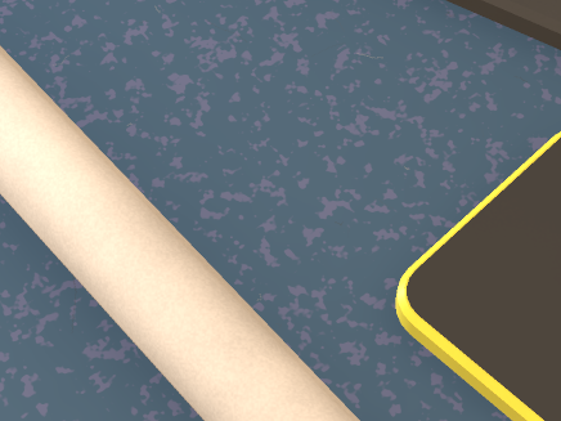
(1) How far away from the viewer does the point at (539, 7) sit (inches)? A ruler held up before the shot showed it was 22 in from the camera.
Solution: 22 in
